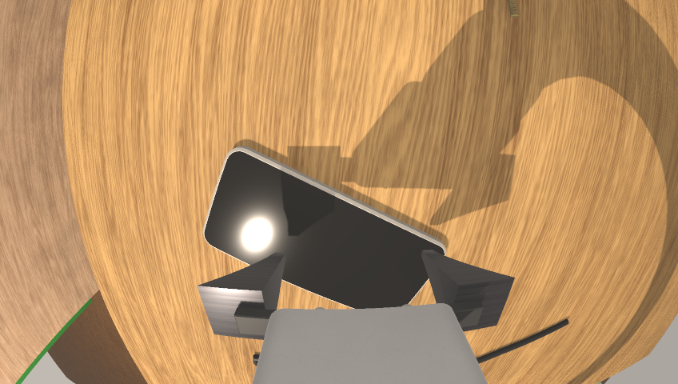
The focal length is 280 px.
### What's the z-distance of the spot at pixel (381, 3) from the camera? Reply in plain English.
13.2 cm.

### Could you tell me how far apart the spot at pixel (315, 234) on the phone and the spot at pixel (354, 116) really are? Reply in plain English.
That's roughly 7.4 cm.

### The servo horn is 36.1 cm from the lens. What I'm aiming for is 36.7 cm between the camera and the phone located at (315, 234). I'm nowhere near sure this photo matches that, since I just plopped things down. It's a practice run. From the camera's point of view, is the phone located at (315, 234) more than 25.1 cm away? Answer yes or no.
No

